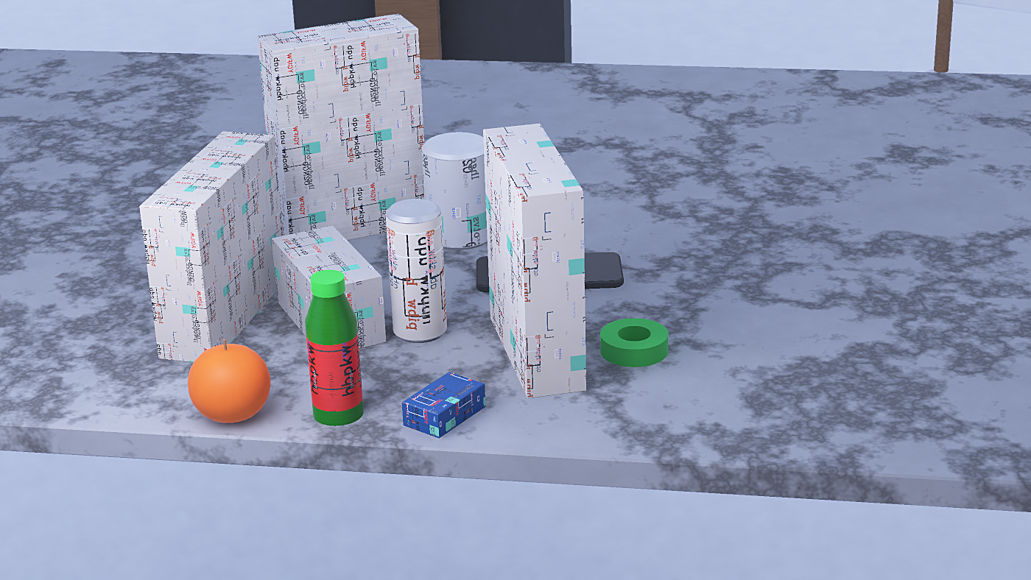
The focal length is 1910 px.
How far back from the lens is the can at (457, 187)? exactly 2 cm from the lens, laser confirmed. That 2 cm doesn't fit this picture. I'd estimate 2 m.
